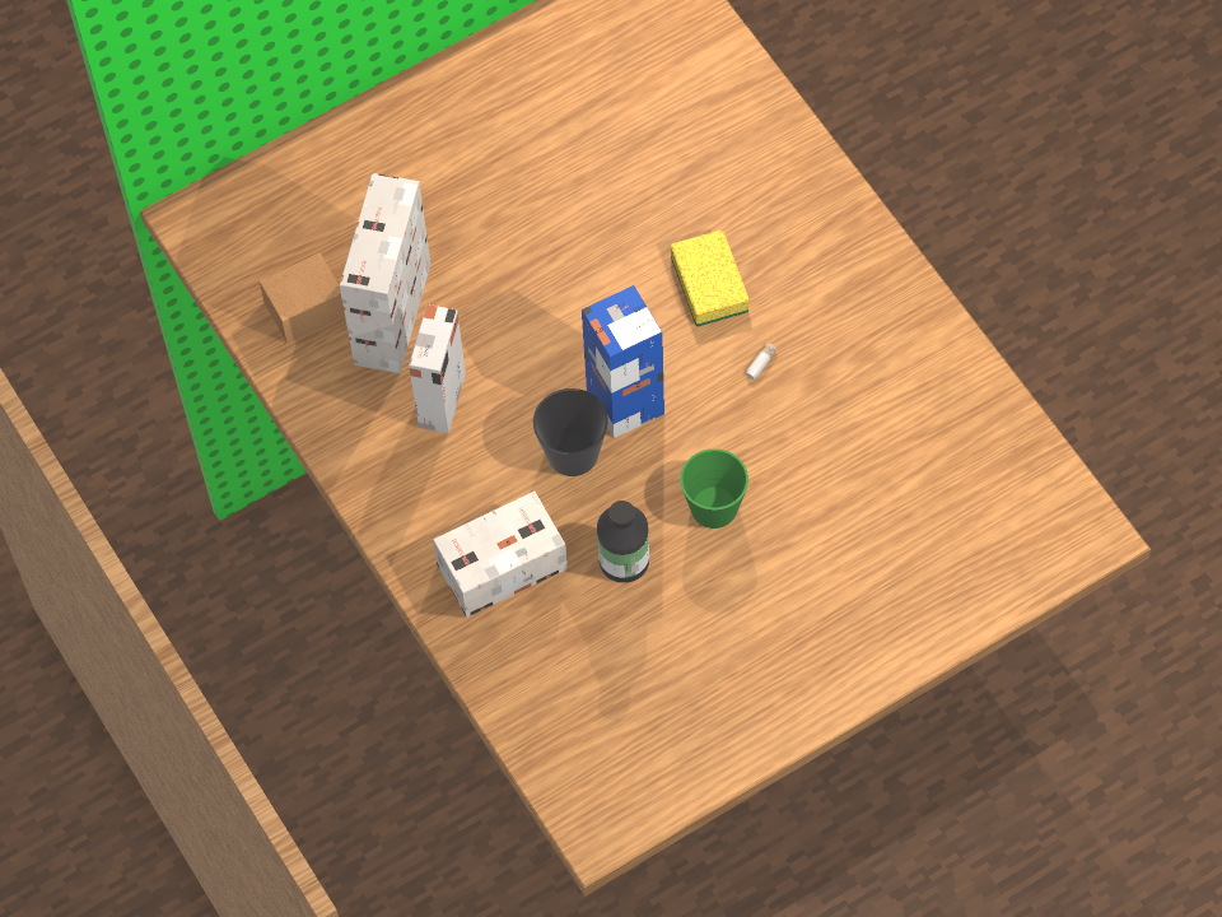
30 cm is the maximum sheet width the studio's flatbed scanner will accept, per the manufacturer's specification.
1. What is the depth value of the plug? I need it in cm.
426 cm.
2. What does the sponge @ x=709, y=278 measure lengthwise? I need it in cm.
11 cm.
